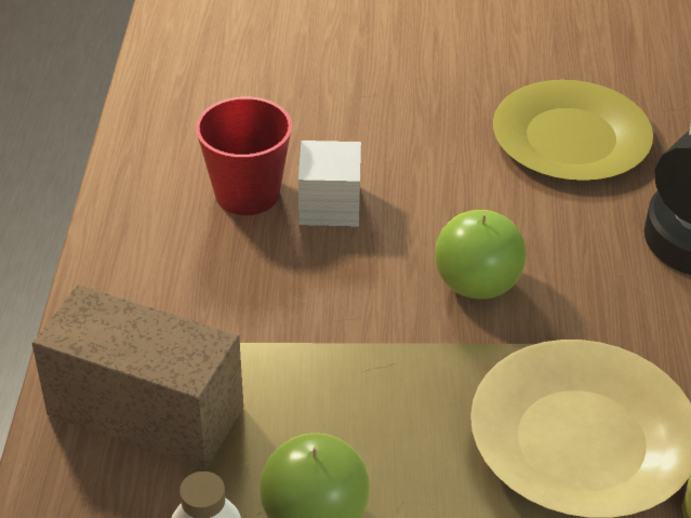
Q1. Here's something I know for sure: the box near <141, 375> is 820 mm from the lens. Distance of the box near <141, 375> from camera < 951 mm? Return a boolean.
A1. True

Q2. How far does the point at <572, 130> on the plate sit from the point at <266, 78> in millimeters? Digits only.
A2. 249

